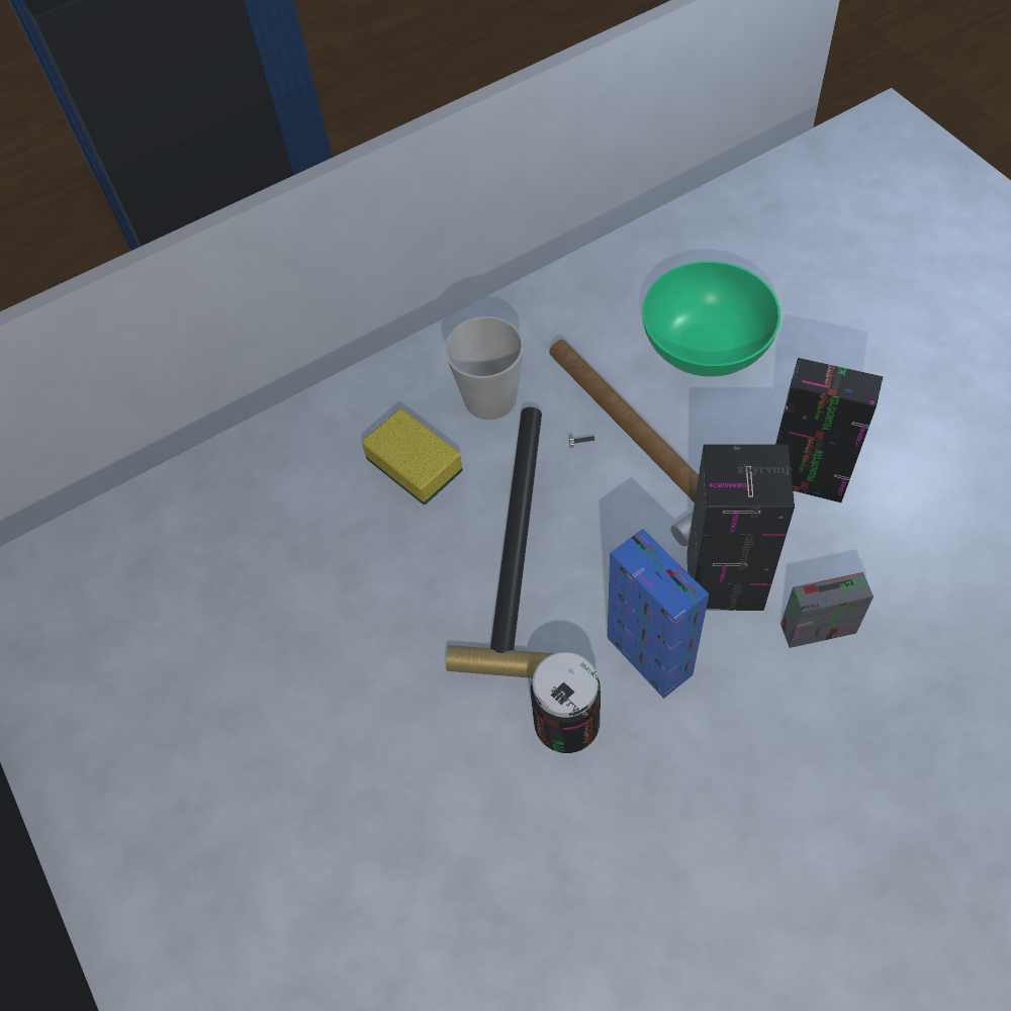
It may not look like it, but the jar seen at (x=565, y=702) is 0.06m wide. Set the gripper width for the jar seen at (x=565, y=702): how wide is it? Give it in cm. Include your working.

Physical size = 6.0 cm, as given
So the width is 6.0 cm.
